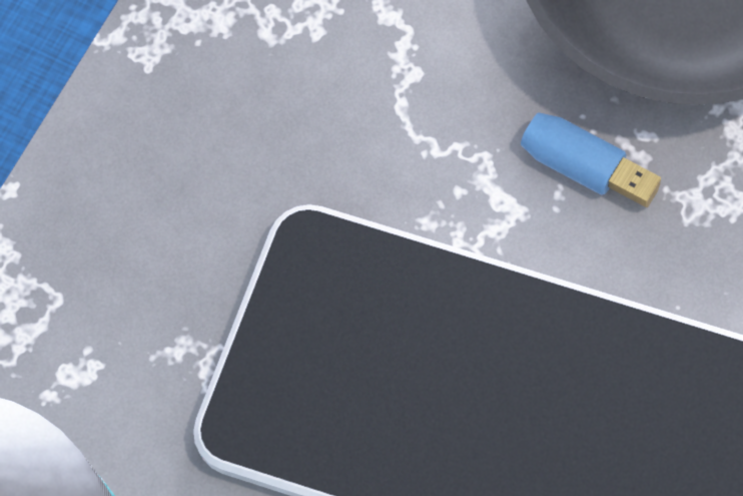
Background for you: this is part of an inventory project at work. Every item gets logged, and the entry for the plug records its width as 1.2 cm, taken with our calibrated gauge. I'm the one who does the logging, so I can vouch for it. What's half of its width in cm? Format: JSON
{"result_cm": 0.6}
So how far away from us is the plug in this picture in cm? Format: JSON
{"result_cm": 50.9}
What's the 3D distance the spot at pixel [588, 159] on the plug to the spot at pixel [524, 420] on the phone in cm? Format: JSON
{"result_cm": 6.9}
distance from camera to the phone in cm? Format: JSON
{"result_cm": 49.1}
